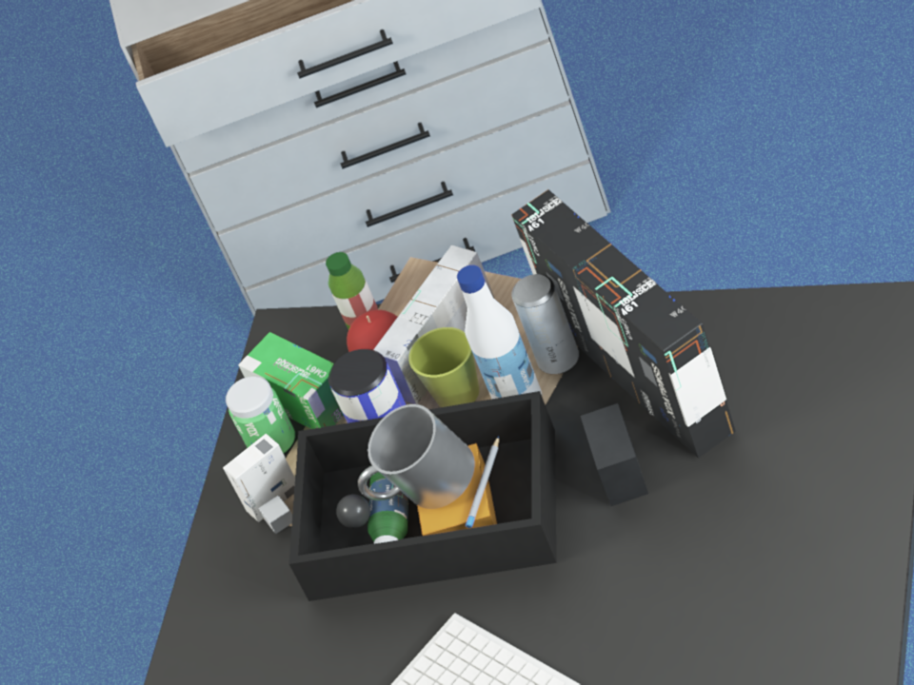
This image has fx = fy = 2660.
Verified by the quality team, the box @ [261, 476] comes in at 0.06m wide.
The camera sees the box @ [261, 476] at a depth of 2.75m.
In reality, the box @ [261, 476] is 0.06m wide.
